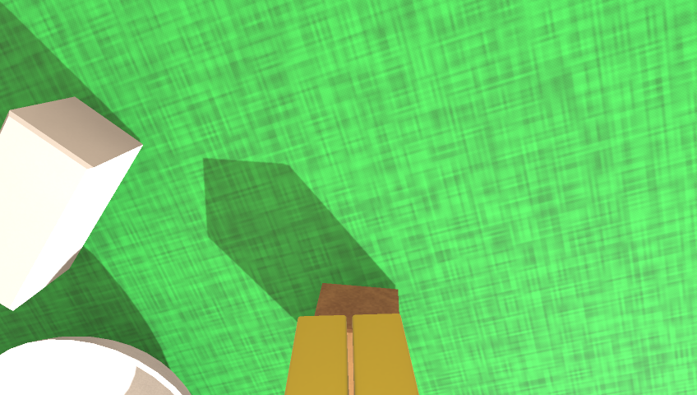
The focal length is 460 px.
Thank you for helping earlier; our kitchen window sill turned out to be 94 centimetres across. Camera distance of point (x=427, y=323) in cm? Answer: 20
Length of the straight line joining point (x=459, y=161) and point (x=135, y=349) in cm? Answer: 16
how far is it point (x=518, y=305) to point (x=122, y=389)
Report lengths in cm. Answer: 19
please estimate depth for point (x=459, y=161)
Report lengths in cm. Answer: 17
